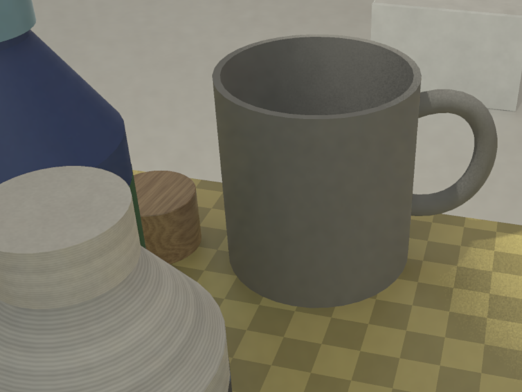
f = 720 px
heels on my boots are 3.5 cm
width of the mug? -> That'd be about 11.6 cm.
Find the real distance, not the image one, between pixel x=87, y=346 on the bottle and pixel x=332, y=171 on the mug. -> Around 13.9 cm.
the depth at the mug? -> Approximately 26.4 cm.
